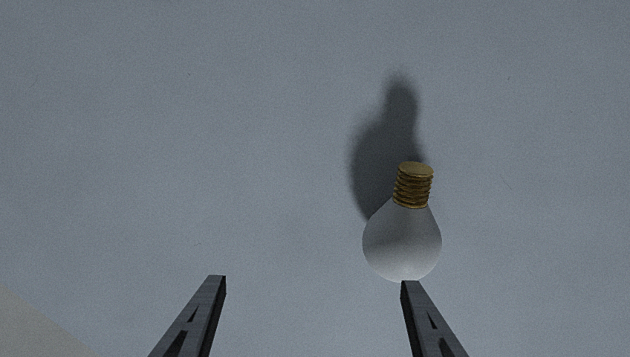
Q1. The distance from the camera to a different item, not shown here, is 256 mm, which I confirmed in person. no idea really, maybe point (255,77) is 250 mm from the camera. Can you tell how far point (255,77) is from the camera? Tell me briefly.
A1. 214 mm or so.

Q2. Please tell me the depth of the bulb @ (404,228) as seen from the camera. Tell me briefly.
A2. The depth is 211 mm.

